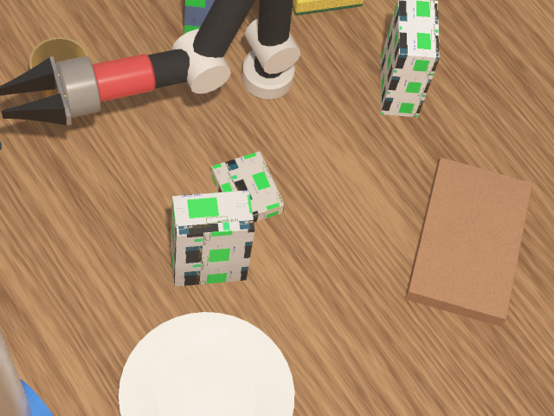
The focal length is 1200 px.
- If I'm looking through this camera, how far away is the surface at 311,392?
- 159cm
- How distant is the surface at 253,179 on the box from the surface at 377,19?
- 37cm
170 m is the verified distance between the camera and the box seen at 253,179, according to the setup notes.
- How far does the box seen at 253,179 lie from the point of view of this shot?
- Roughly 170cm. The 170 m figure must have the wrong number or unit.
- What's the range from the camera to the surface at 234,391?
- 158cm
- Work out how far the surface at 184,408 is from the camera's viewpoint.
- 156cm
